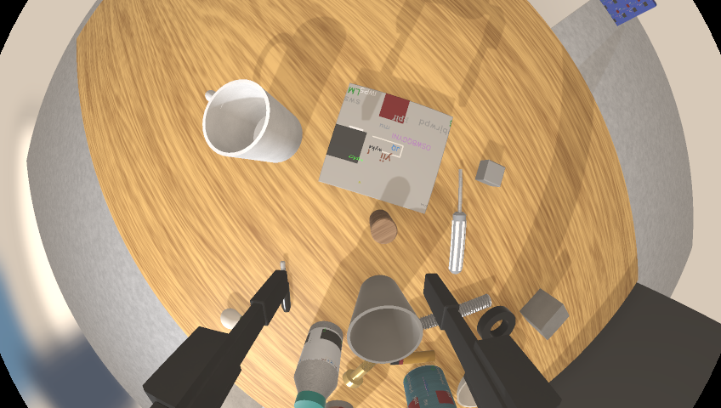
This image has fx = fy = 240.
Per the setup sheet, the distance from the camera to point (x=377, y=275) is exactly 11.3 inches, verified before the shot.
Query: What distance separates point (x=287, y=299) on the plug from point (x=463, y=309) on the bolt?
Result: I get 8.9 inches.
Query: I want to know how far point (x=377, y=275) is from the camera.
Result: 11.3 inches, going by the figure you gave.
